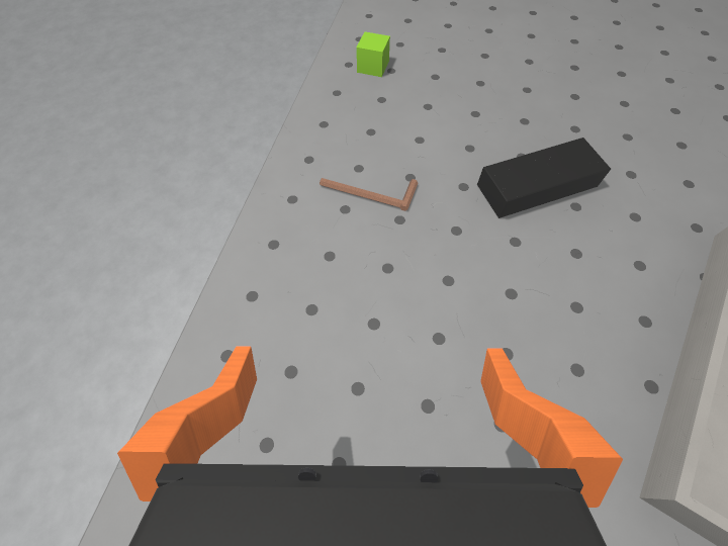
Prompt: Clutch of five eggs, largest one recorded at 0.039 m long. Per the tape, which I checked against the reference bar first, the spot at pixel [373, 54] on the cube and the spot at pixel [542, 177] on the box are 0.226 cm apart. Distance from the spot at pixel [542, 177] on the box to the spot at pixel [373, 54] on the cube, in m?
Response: It looks closer to 0.226 m, so I'd double-check that 0.226 cm.

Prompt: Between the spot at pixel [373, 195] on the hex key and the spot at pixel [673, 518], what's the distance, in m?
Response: roughly 0.306 m

